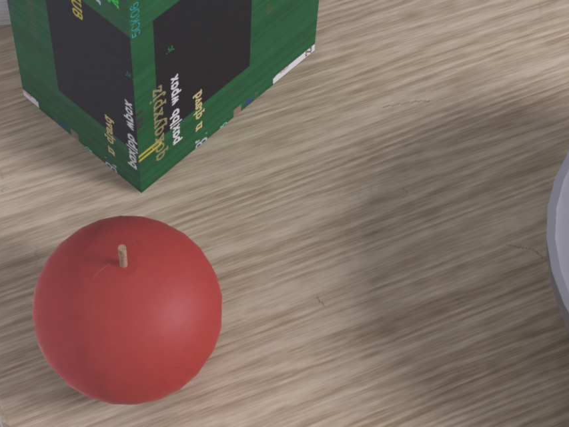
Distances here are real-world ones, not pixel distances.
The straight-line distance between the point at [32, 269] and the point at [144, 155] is 0.059 m.
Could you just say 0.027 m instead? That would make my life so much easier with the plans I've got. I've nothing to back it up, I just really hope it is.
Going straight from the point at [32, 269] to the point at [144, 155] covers 0.059 m.
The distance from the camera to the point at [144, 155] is 0.524 m.
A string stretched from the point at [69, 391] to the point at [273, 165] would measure 0.122 m.
